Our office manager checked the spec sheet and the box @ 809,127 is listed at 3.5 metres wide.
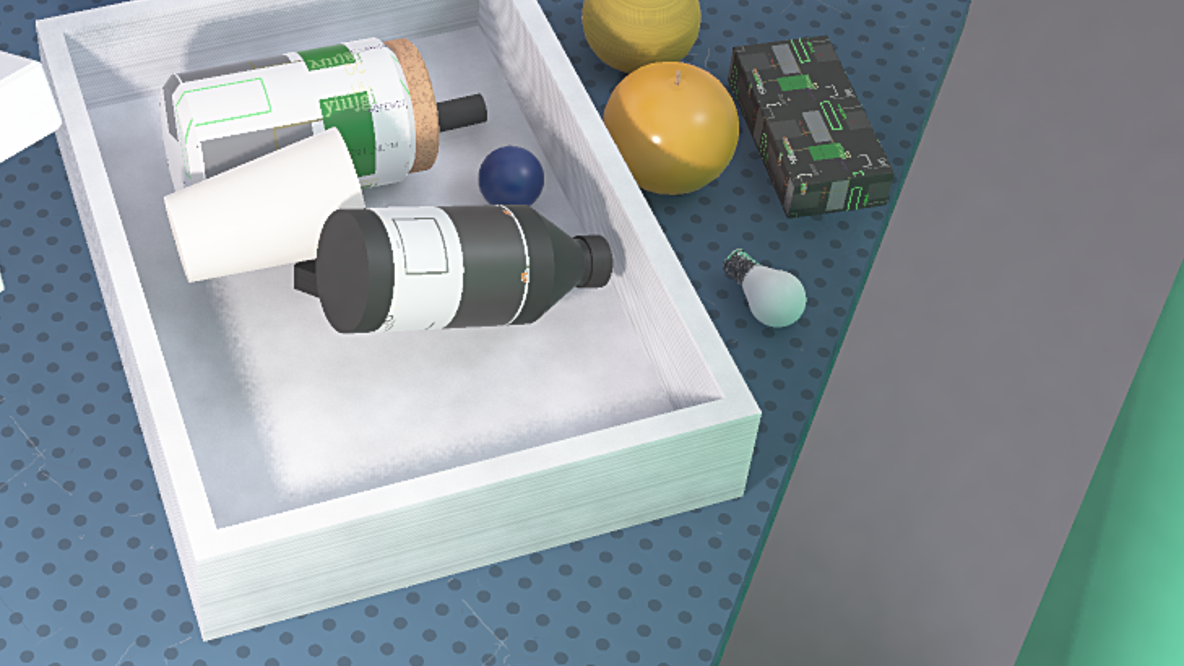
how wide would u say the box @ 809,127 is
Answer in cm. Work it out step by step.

3.5 metres can't be right, so I'll go by the picture.
Depth ~ 132.3 cm
Edge pixels: (757, 148), (860, 104)
Span in pixels = sqrt((860 - 757)**2 + (148 - 104)**2) = 112 px
Focal length ~ 2160 px
Real span = depth * span in pixels / focal length = 132.3 * 112 / 2160 = 6.9 cm
